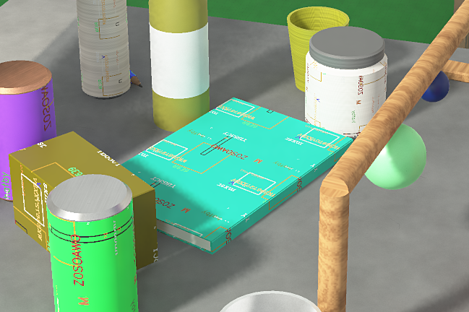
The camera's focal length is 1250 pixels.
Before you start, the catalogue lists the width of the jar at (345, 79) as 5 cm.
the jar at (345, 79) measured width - 5 cm
